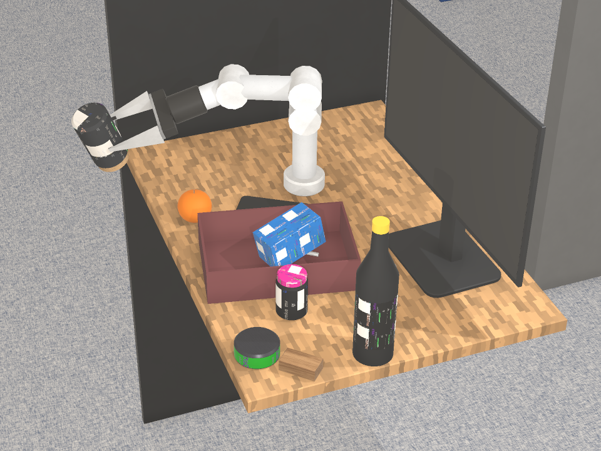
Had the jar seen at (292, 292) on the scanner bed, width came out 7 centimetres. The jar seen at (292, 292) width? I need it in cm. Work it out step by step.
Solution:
Physical span = 7.0 cm (as stated)
There's nothing to calculate: the width is 7.0 cm.
